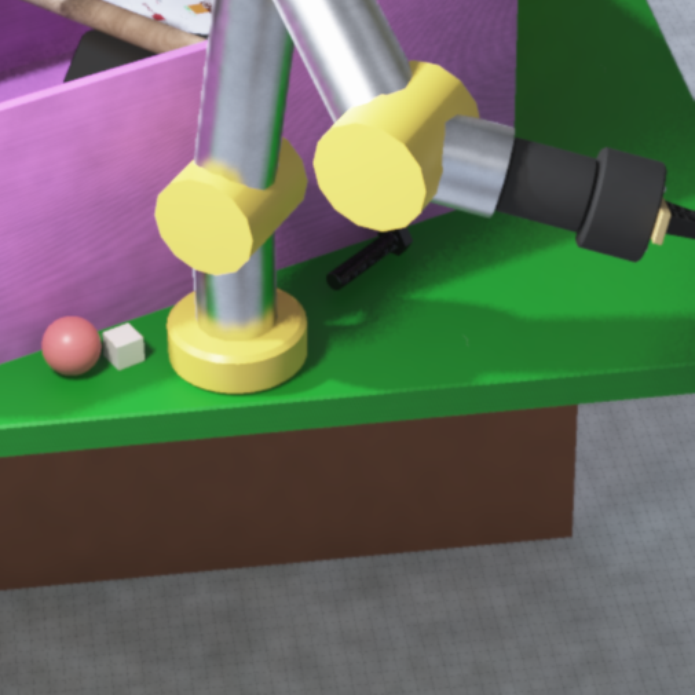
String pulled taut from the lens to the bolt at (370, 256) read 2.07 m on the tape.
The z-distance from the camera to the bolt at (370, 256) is 2.07 m.
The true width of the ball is 0.04 m.
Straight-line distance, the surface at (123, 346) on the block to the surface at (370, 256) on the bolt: 0.21 m.
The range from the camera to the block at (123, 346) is 1.99 m.
